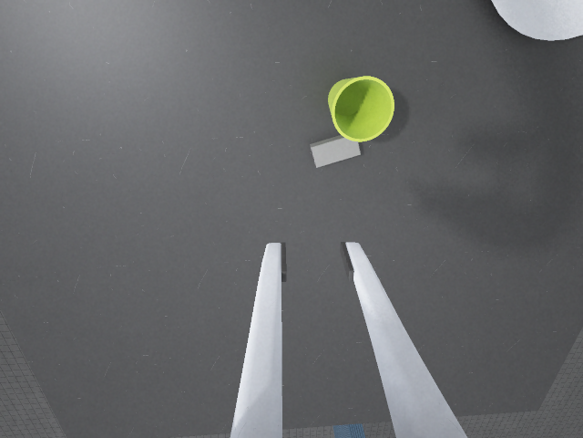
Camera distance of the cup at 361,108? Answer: 422 mm.
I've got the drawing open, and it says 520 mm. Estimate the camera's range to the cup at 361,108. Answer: 520 mm.
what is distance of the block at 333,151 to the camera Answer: 538 mm.
